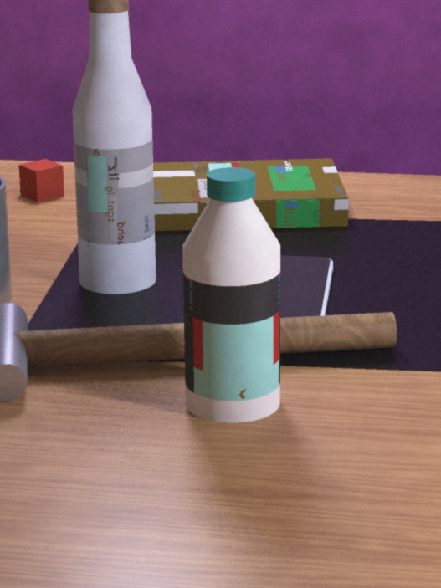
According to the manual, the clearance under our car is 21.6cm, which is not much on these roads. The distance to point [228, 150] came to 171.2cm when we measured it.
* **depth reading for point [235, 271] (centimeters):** 95.7
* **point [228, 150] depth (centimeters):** 171.2
